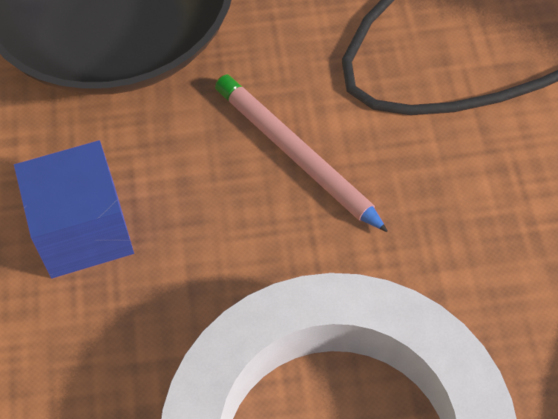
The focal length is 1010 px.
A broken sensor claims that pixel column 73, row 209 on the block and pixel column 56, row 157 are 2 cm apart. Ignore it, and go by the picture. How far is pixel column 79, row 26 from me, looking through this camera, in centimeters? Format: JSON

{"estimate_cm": 43.3}

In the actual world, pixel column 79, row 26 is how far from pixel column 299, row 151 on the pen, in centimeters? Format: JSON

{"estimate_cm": 11.6}

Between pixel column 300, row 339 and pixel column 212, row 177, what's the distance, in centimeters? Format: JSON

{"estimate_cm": 8.4}

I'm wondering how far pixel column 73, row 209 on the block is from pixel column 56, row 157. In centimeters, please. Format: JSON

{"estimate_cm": 2.3}

